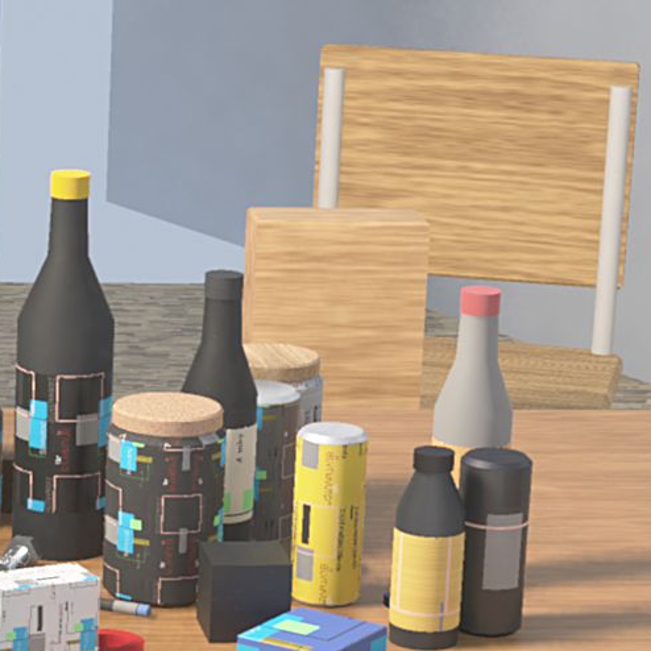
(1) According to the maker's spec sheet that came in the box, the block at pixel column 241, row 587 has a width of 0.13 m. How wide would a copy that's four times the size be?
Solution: 0.52 m
